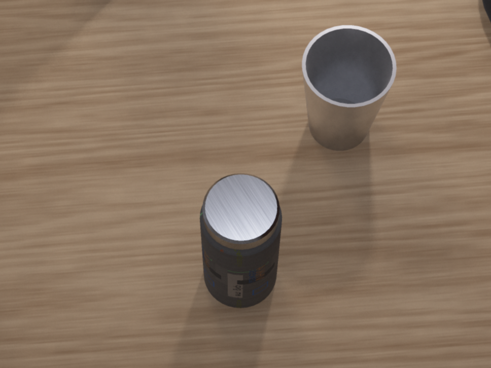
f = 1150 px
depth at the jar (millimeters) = 836
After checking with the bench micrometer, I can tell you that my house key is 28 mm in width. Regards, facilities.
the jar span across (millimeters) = 58
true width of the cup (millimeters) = 73
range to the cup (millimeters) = 1020
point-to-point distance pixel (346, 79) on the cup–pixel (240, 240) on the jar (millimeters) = 247
